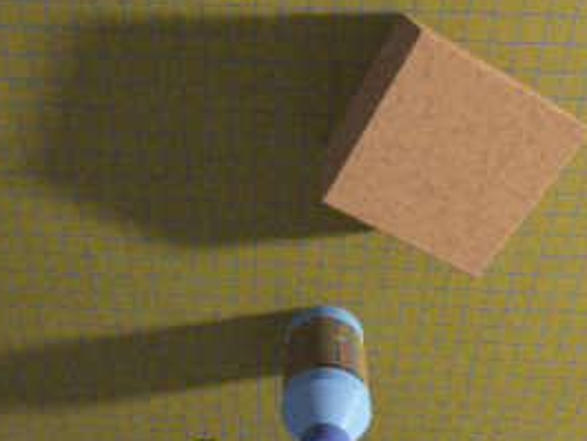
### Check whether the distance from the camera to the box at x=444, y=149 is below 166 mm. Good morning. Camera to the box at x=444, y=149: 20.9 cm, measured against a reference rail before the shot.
nope

